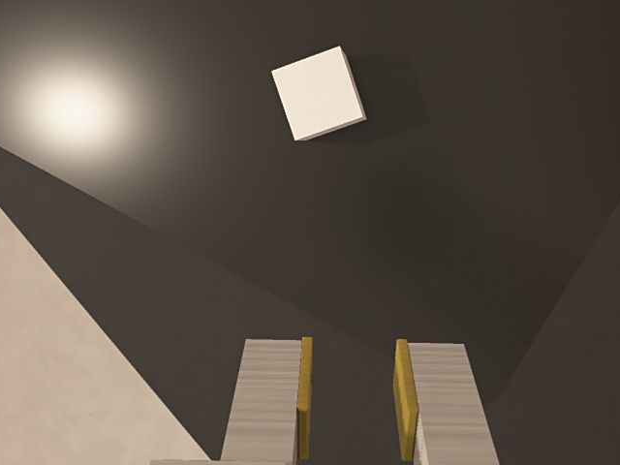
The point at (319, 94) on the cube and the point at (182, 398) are 9 inches apart.
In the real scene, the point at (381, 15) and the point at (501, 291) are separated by 7 inches, point to point.
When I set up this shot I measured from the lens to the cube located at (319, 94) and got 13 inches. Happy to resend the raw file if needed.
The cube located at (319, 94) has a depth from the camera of 13 inches.
